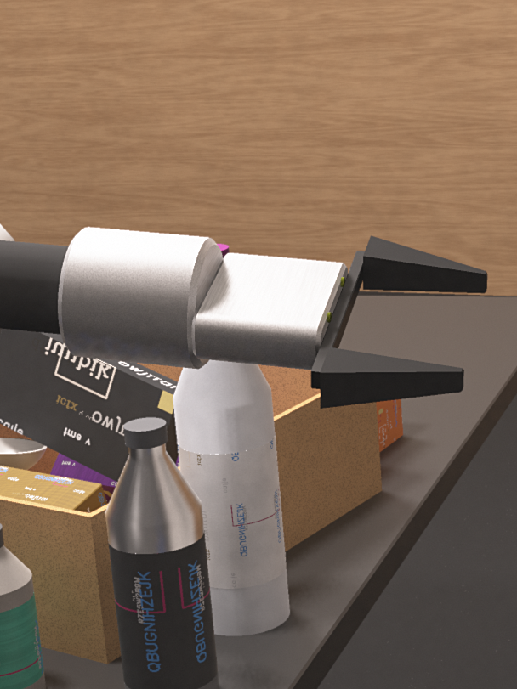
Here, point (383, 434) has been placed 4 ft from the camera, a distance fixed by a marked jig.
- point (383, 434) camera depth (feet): 4
